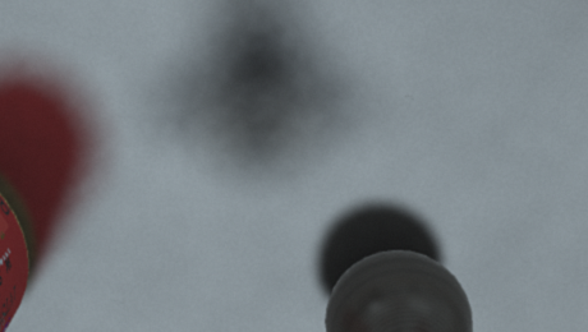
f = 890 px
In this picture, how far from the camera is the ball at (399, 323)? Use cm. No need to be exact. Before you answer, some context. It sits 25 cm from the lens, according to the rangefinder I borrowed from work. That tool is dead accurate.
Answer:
25
